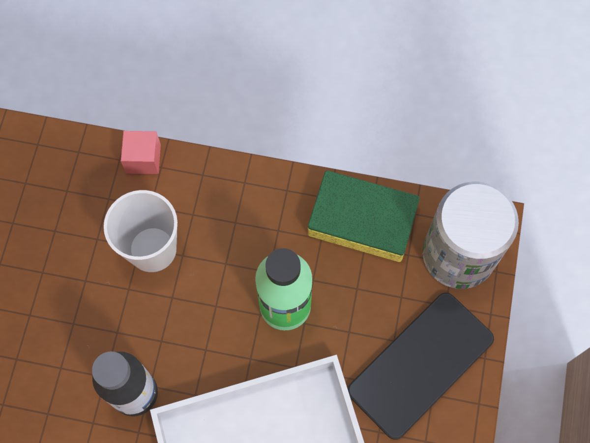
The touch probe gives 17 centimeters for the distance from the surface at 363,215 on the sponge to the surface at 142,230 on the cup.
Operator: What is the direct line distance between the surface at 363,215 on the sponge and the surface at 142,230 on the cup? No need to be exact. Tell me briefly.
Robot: Straight line: 17 centimeters.
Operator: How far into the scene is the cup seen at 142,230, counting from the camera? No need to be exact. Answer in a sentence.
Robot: It's 72 centimeters away.
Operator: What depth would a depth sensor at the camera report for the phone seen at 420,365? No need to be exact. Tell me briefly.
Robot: 68 centimeters from the camera.
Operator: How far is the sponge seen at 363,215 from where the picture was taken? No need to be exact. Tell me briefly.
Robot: 71 centimeters.
